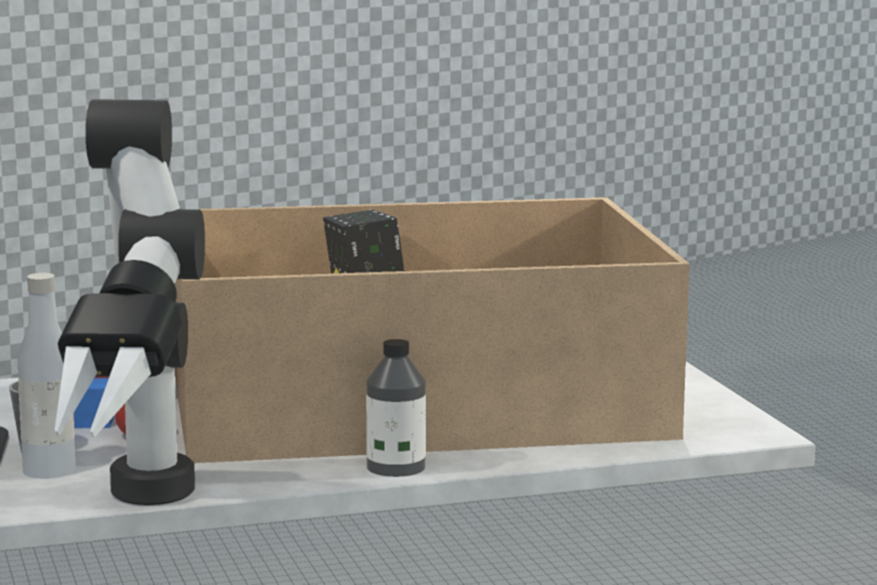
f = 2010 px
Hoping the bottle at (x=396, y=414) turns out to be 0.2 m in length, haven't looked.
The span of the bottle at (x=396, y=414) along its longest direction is 0.16 m.
